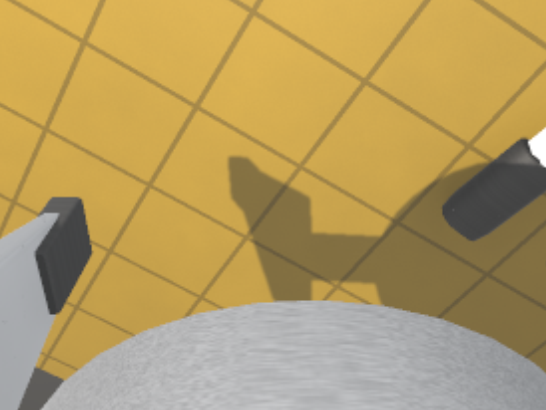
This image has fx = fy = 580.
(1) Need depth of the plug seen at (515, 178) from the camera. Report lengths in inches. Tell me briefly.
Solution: I'd say 7.1 in.
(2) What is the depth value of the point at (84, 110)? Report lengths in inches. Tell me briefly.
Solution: Roughly 8.4 in.
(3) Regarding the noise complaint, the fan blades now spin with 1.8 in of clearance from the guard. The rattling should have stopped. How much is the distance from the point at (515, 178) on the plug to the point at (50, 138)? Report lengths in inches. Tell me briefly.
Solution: They're about 6.5 in apart.
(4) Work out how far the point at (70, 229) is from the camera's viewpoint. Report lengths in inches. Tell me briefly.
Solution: The camera is 5.3 in from the point at (70, 229).
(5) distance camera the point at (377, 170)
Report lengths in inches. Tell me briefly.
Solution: 8 in or so.
